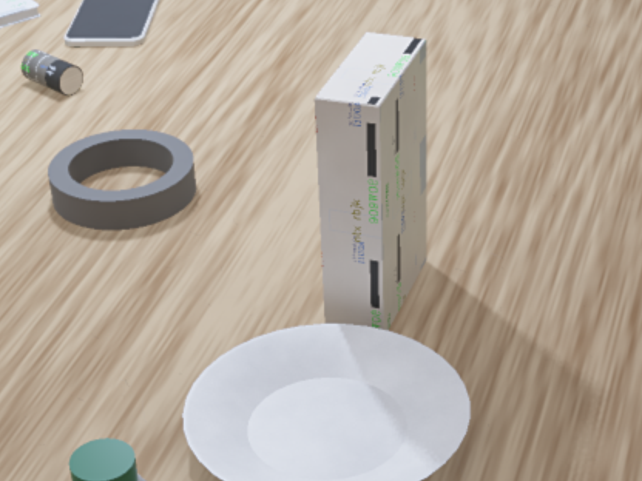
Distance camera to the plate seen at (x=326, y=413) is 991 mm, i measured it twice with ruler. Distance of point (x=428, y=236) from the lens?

Approx. 1184 mm.

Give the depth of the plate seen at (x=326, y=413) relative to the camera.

991 mm.

